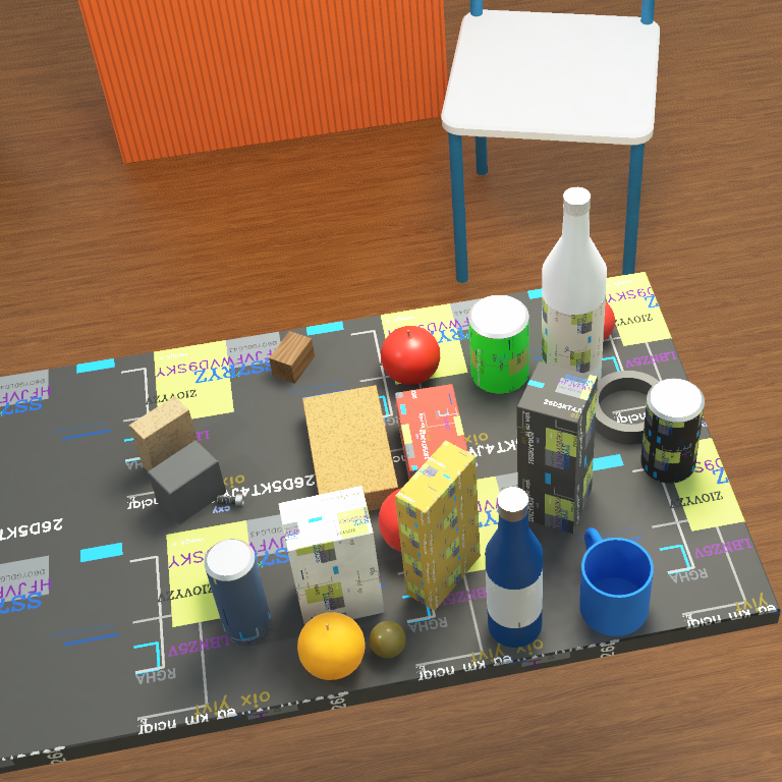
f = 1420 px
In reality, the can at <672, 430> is 0.06 m wide.
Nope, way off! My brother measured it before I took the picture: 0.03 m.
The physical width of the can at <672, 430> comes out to 0.03 m.
